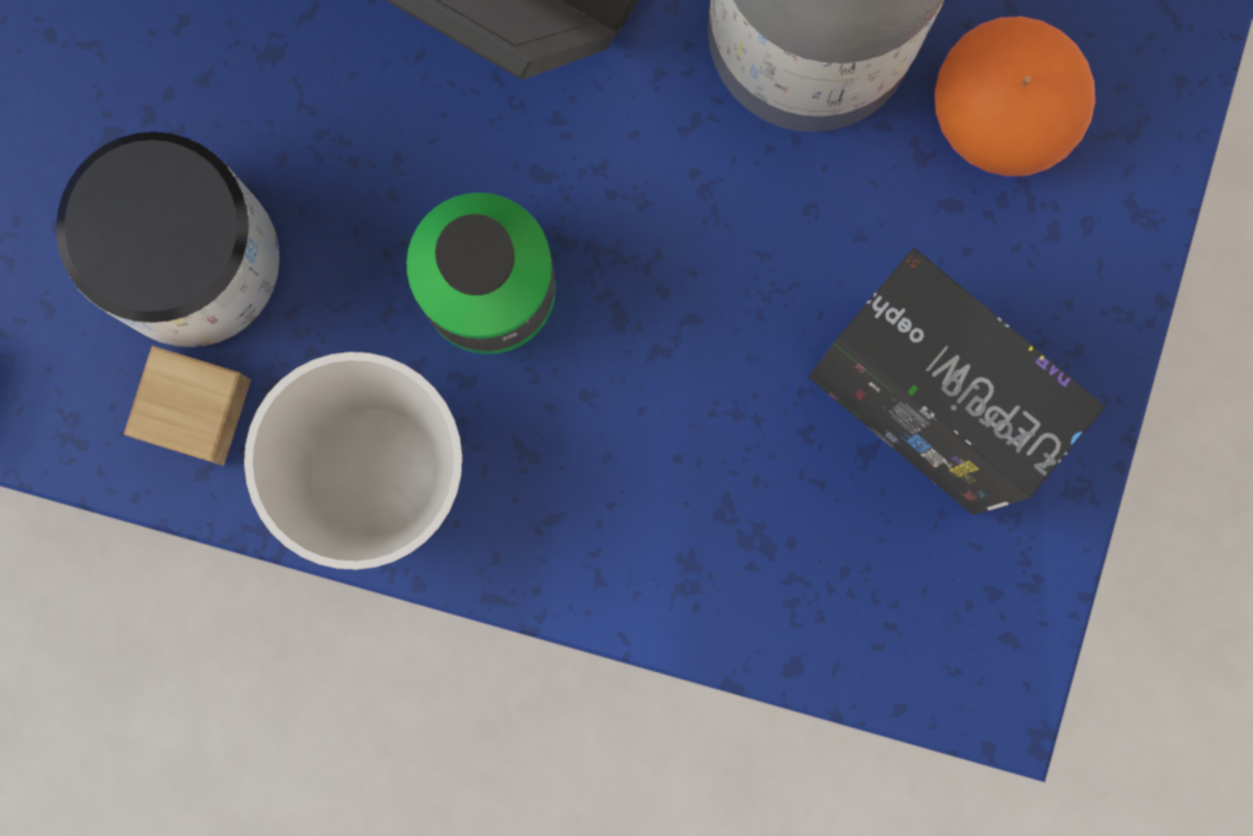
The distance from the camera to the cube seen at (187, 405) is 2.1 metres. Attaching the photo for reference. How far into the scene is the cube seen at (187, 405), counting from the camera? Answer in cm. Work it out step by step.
Distance from the camera = 210.0 cm (from the question)
So the depth is 210.0 cm.
